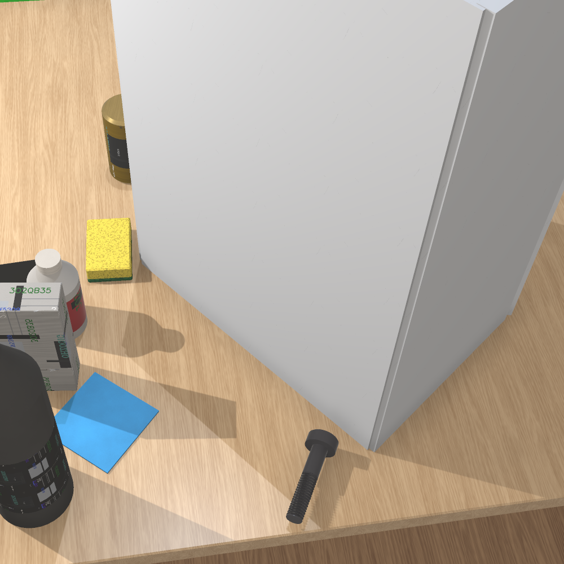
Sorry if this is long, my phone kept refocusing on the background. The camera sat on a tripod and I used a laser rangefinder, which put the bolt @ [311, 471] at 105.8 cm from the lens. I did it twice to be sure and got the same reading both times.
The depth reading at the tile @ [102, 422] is 111.3 cm.
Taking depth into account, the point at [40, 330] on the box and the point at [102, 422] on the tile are 15 cm apart.
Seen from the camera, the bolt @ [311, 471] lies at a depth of 105.8 cm.
